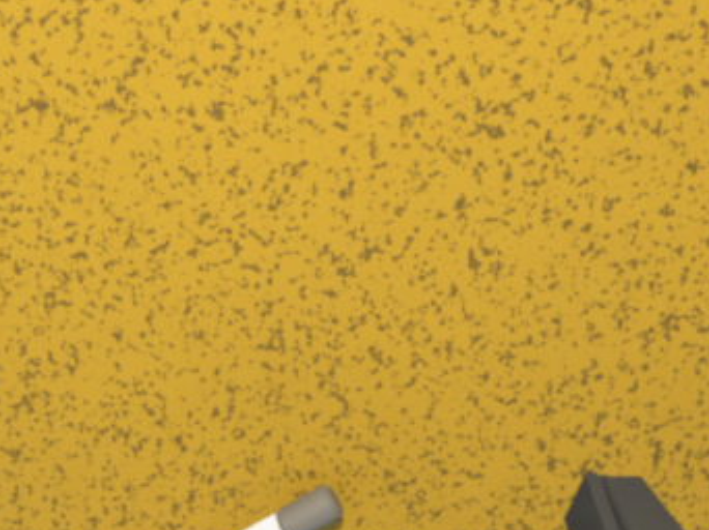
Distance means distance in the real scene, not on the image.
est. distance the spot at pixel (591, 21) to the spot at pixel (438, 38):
28 mm
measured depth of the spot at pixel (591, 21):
165 mm
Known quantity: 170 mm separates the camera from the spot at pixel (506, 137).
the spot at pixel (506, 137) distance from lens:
170 mm
